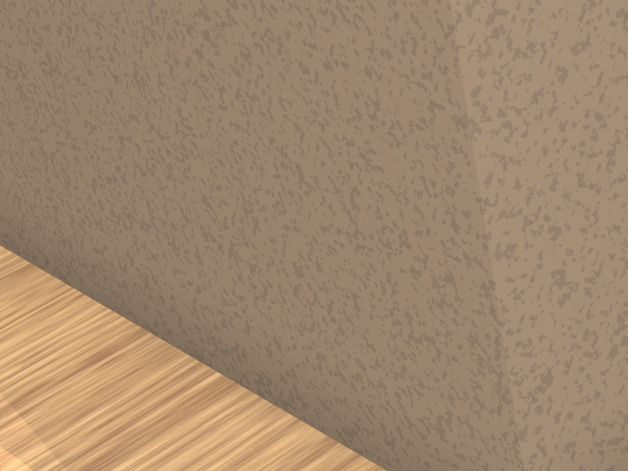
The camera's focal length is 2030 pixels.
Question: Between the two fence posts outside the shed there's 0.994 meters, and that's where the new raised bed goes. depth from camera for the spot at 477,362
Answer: 0.578 meters

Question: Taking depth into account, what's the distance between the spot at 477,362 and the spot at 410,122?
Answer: 0.074 meters

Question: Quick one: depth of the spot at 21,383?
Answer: 0.744 meters

